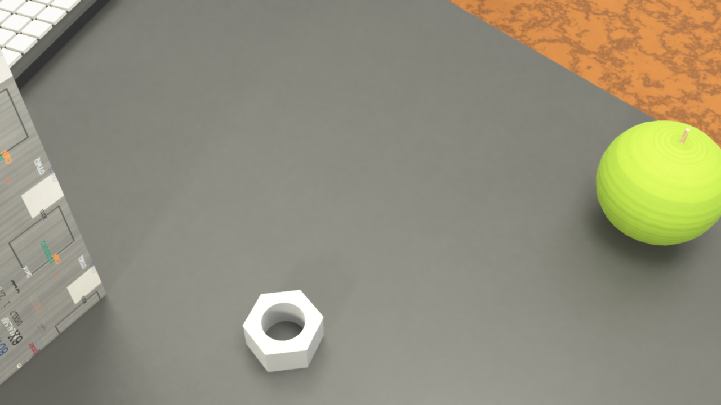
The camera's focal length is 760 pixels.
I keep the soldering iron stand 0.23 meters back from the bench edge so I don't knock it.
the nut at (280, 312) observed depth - 0.435 meters
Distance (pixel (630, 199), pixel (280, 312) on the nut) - 0.215 meters
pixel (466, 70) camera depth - 0.591 meters
